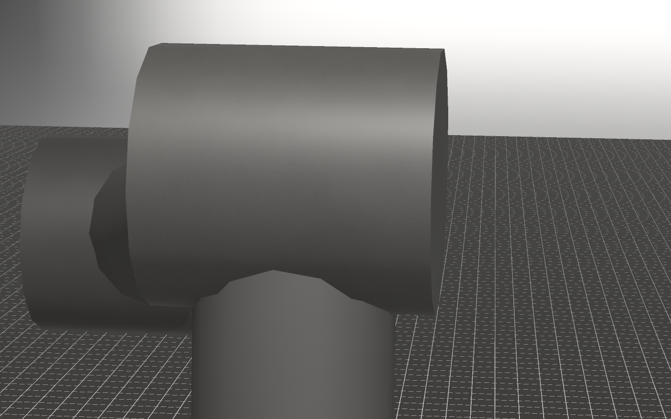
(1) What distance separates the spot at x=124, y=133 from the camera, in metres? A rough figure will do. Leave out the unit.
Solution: 4.8
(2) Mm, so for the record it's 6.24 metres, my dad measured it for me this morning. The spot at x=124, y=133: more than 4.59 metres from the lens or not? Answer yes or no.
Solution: yes
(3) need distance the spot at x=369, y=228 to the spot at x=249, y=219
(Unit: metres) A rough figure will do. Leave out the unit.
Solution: 0.06
